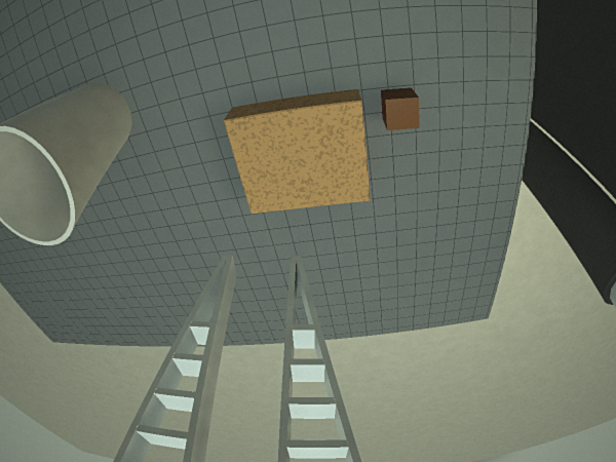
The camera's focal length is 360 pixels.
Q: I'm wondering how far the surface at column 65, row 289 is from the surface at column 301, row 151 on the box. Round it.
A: 34 cm.
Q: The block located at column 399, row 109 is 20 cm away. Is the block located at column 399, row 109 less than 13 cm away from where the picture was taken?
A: Nope.
